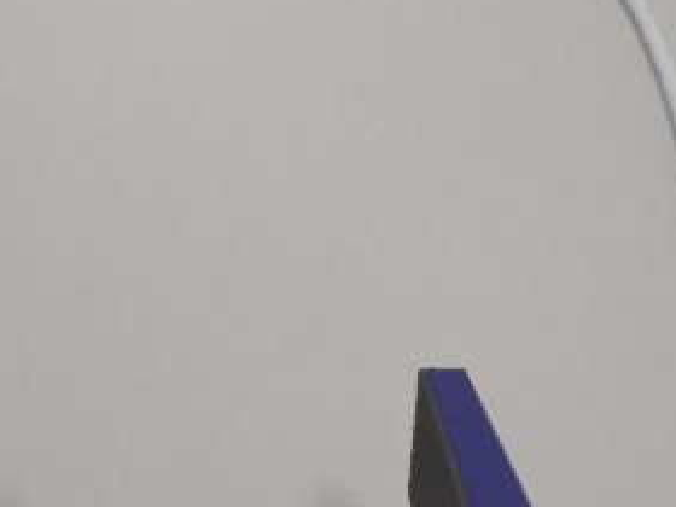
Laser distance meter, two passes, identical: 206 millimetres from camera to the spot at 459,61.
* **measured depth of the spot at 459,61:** 206 millimetres
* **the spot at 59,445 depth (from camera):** 183 millimetres
